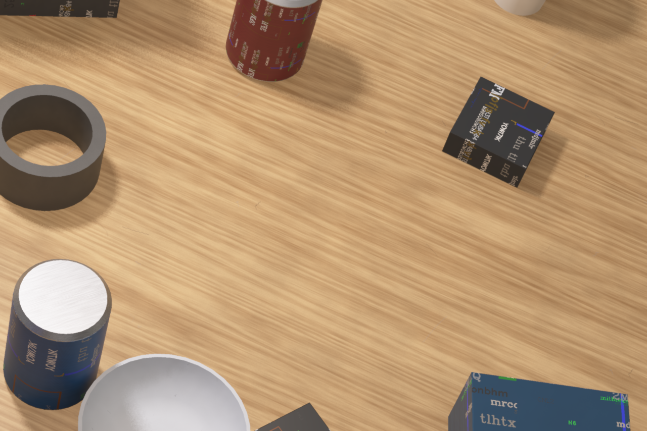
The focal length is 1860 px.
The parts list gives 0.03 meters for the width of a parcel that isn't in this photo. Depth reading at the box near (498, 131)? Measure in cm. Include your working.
Physical span ≈ 7.6 cm
Endpoints: (460, 112), (535, 150)
Apparent span = √((535 - 460)² + (150 - 112)²) = 84 px
Depth = focal length · physical span / apparent span = 1860 · 7.6 / 84 = 168.3 cm
